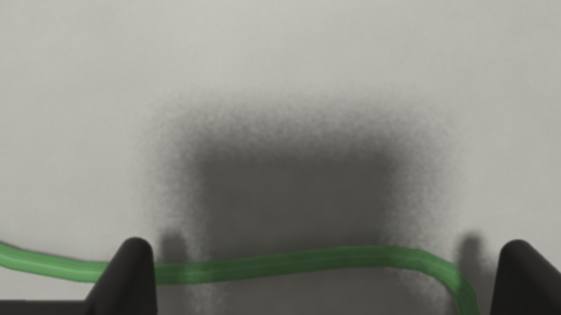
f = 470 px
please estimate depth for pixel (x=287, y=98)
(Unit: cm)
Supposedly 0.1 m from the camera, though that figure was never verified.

About 11.3 cm.

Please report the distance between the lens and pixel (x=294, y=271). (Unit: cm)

About 12.1 cm.

